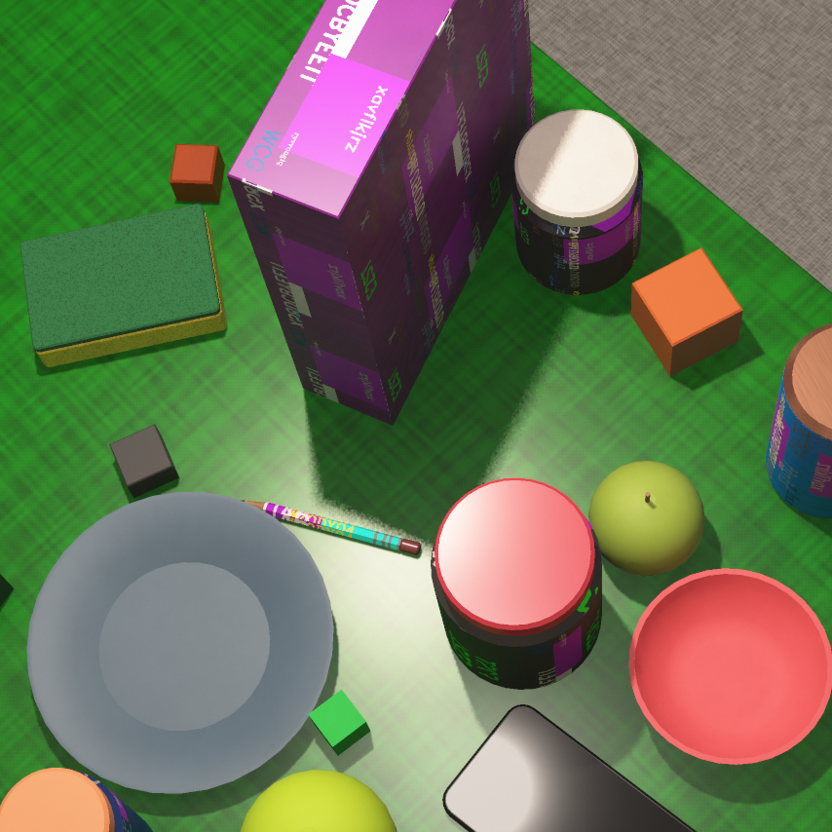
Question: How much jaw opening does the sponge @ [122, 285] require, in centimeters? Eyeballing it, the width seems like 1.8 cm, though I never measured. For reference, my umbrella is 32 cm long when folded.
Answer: I'd estimate 7.7 cm.

